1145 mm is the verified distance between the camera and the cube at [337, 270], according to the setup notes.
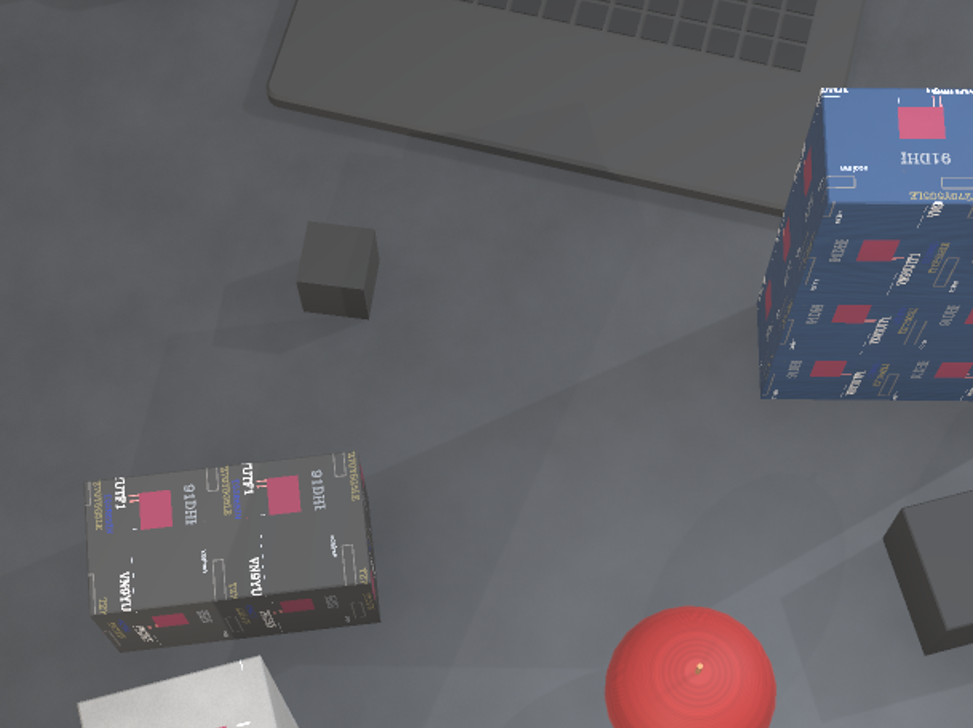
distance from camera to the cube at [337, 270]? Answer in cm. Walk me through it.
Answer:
Depth ≈ 114.5 cm (given)
Answer: 114.5 cm
